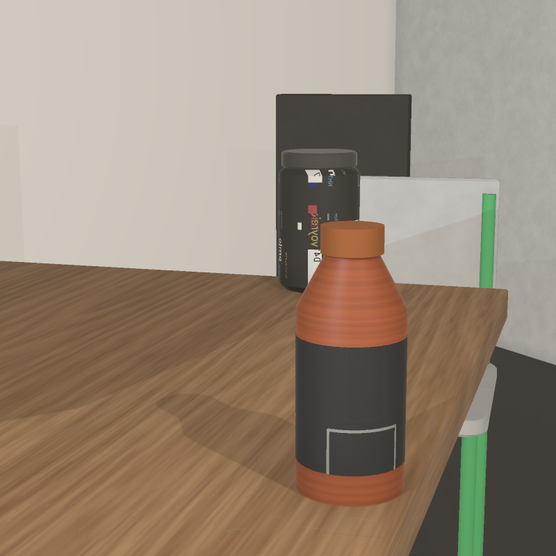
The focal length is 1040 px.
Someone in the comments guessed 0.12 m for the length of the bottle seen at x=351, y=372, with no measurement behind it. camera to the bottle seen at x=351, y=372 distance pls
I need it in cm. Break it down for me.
Real size: about 13.2 cm
Edges: (351, 221), (351, 506)
Apparent size = 506 - 221 = 285 px
Depth = focal length * real size / apparent size = 1040 * 13.2 / 285 = 48.2 cm
